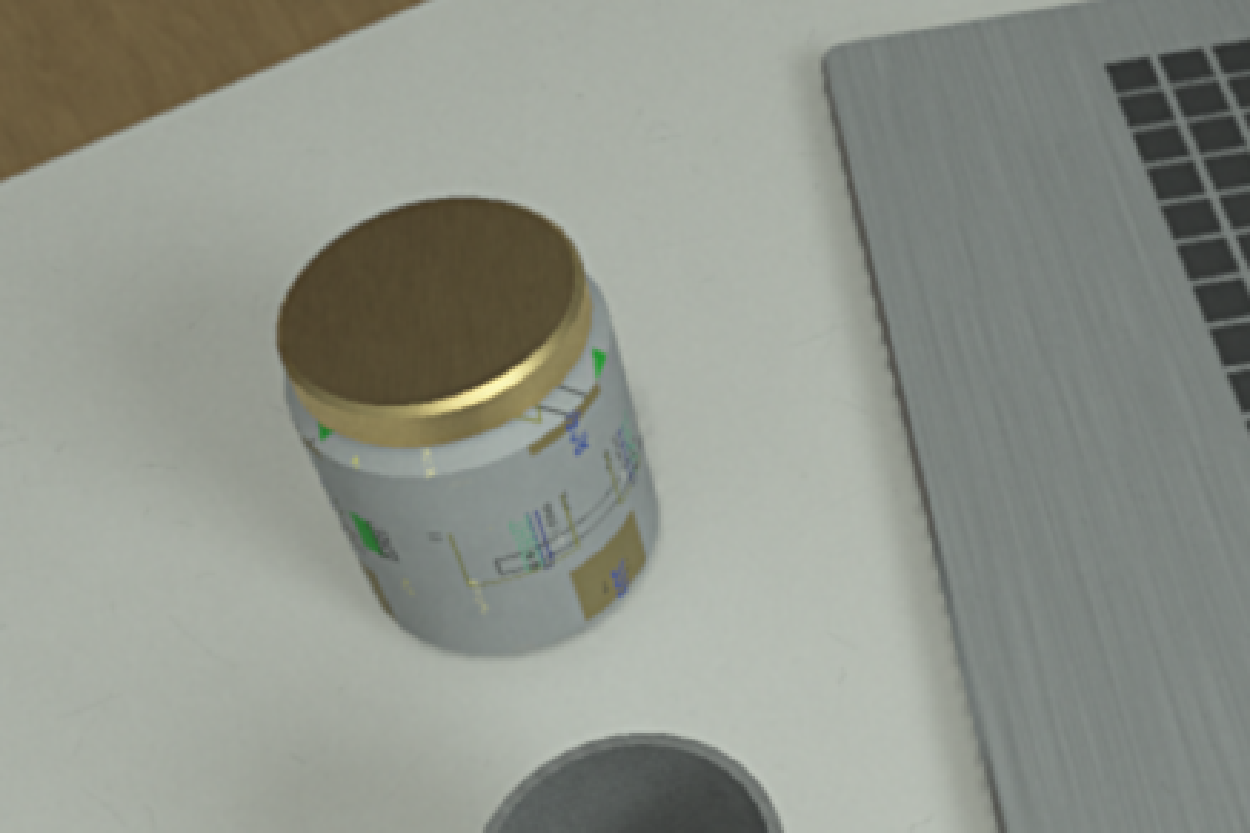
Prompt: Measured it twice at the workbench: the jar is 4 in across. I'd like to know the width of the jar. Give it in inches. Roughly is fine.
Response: 4 in.

